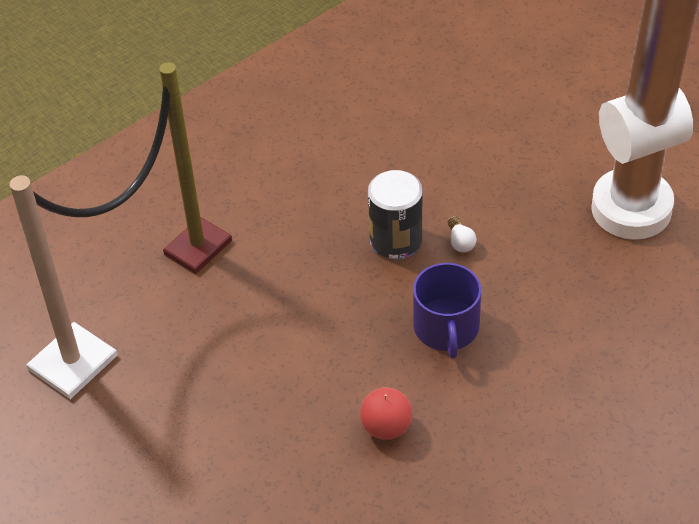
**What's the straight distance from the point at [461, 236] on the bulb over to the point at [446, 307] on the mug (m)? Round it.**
Around 0.1 m.

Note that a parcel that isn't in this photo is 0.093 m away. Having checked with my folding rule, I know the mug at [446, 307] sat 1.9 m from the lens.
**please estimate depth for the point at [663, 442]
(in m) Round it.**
The depth is 1.8 m.

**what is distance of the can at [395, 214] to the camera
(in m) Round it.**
It's 1.9 m away.

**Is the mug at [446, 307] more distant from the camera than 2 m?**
No.

